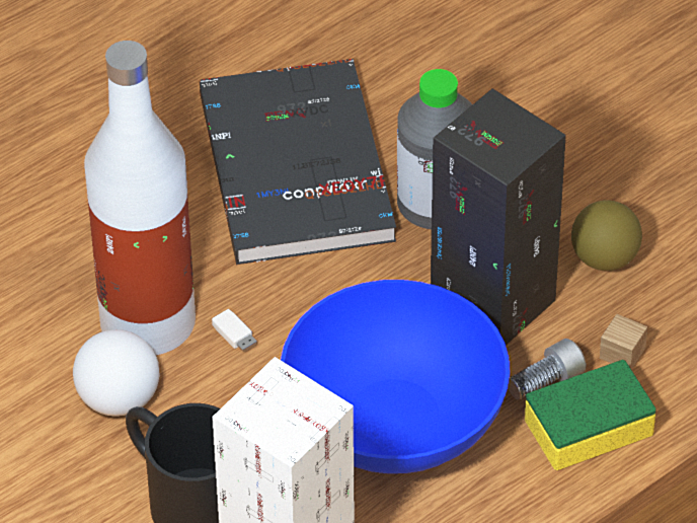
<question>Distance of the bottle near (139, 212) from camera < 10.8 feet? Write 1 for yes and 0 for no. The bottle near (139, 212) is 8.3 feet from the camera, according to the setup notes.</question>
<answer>1</answer>
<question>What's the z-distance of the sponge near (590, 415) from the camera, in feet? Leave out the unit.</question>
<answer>8.5</answer>
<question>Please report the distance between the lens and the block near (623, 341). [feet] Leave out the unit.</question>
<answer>8.6</answer>
